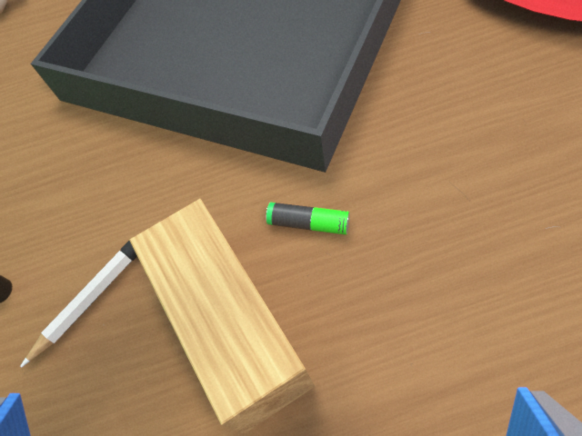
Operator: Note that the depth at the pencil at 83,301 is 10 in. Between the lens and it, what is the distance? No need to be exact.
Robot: 10 in.
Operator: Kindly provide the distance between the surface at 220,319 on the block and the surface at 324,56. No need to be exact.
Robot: About 8 in.
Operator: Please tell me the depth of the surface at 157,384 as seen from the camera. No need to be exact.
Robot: About 9 in.
